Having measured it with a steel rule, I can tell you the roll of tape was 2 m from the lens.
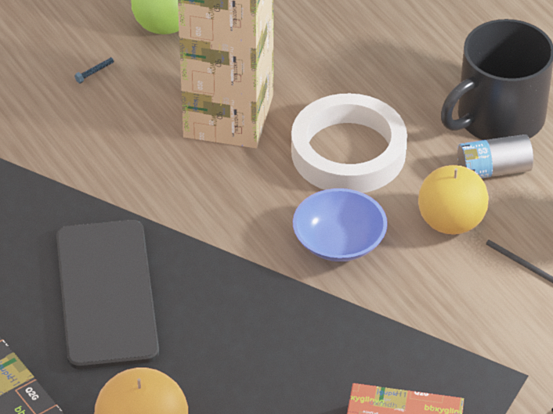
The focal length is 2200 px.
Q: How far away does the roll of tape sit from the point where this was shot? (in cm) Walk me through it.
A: Depth ≈ 200.0 cm (your figure)
No estimate is needed, so the answer is 200.0 cm.
